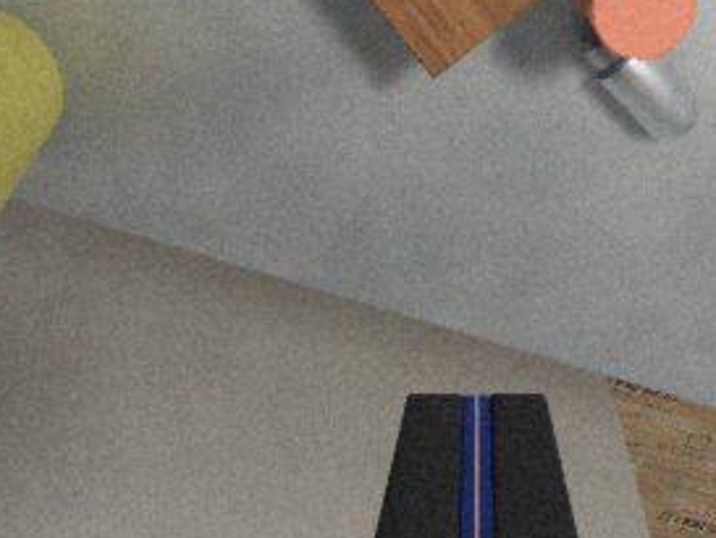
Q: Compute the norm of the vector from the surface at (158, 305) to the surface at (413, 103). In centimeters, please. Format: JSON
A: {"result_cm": 68.8}
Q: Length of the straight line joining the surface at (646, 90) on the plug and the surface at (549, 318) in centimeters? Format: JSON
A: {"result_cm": 11.6}
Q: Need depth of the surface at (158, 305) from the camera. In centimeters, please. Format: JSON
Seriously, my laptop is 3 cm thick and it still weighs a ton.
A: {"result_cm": 100.3}
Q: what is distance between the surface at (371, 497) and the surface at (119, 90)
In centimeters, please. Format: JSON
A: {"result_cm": 54.9}
